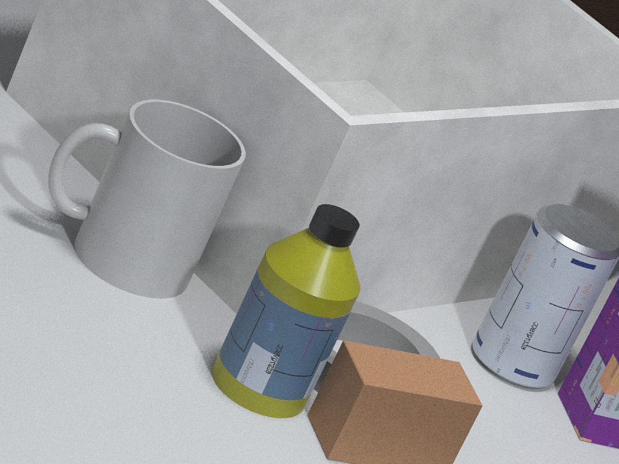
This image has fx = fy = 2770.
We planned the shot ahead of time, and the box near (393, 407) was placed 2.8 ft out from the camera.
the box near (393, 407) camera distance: 2.8 ft.
